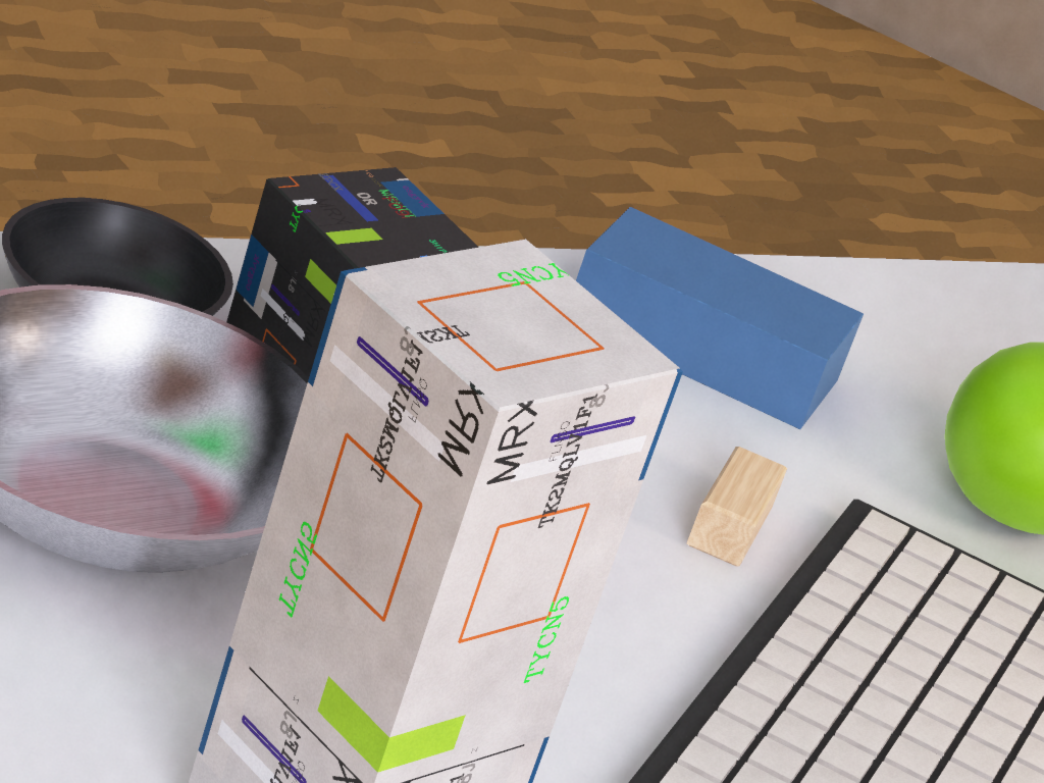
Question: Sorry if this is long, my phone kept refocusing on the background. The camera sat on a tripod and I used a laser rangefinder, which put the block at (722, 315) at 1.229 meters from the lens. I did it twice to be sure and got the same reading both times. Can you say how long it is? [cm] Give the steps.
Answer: Depth = 122.9 cm (from the question)
Opposite edges: (584, 258), (839, 374)
Apparent span = √((839 - 584)² + (374 - 258)²) = 280 px
Focal length ≈ 3310 px
Physical span = depth × apparent span / focal length = 122.9 × 280 / 3310 = 10.4 cm
